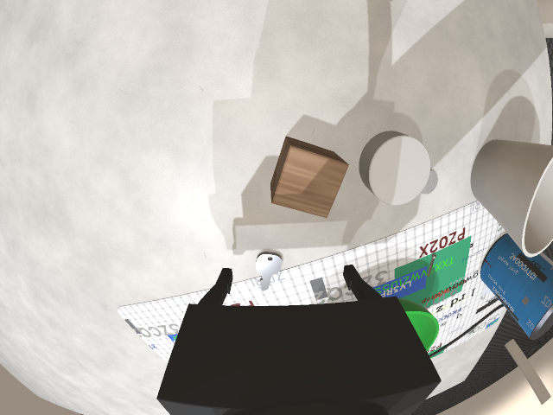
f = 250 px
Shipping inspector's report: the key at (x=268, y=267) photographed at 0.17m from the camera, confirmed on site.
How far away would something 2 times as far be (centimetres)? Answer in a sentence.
It works out to 34 centimetres.
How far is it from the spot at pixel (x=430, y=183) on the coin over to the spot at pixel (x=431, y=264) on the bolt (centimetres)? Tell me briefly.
7.4 centimetres
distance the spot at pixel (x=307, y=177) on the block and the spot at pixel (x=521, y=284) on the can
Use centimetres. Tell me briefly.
20.9 centimetres
